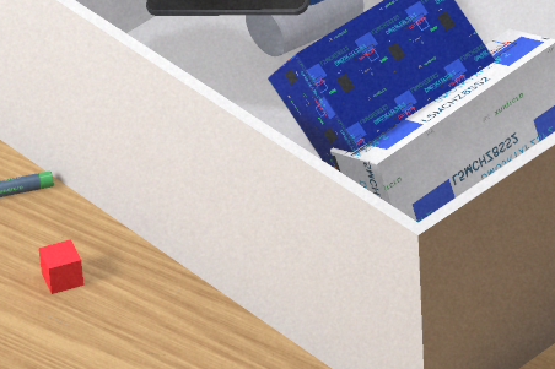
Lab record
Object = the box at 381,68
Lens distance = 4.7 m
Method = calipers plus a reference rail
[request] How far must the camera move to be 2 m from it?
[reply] It works out to 2.7 m.
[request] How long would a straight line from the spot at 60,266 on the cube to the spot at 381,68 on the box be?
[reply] The 3D distance between the spot at 60,266 on the cube and the spot at 381,68 on the box comes to 0.5 m.
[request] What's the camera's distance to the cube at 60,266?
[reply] The scene depth at the cube at 60,266 is 4.8 m.
